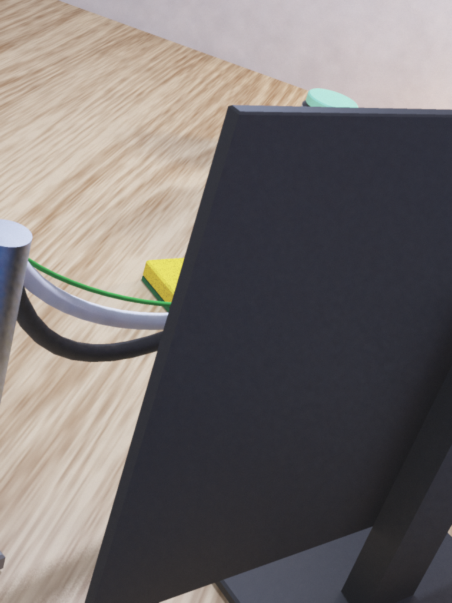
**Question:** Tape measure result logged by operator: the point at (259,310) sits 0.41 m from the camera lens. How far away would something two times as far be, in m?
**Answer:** 0.82 m

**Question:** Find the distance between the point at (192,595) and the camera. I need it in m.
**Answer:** 0.61 m

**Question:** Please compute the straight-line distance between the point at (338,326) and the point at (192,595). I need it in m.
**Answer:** 0.25 m

